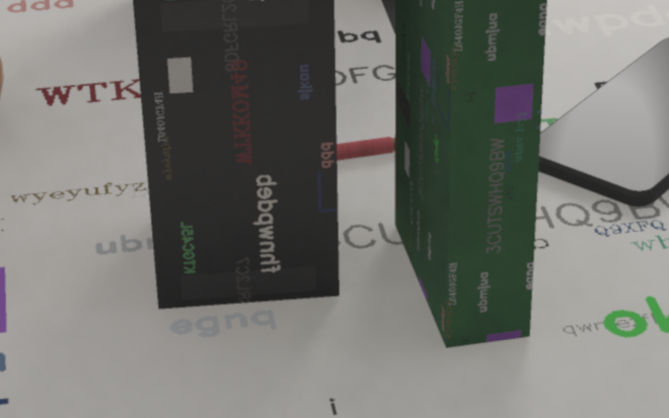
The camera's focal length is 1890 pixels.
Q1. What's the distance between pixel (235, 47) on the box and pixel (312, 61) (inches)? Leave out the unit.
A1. 1.2

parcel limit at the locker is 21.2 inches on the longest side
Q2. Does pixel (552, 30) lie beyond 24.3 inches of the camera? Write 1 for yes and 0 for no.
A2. 1

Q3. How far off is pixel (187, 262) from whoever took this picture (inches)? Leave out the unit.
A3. 30.2

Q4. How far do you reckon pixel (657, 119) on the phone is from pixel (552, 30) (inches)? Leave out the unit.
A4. 4.4

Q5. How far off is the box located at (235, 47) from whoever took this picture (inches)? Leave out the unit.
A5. 28.2

